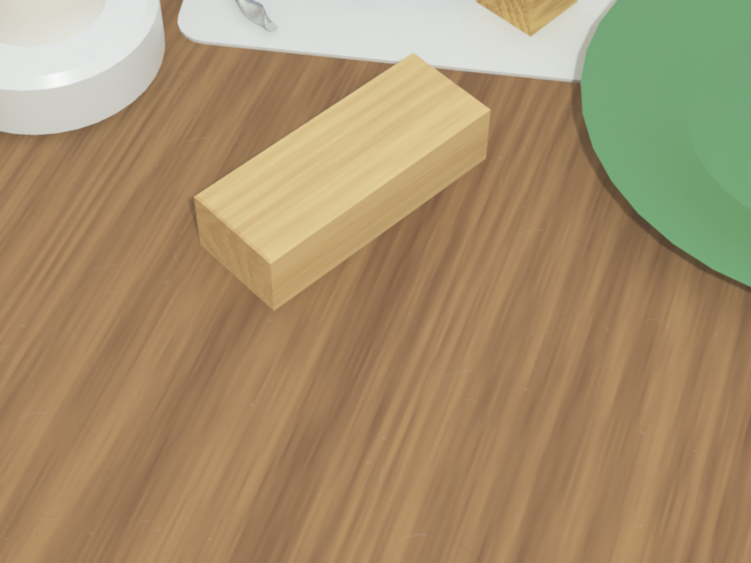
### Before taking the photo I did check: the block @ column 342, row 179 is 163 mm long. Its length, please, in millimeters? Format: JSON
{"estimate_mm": 163}

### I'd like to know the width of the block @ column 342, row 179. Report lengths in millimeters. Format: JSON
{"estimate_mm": 71}

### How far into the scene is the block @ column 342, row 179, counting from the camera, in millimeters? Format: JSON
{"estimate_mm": 783}

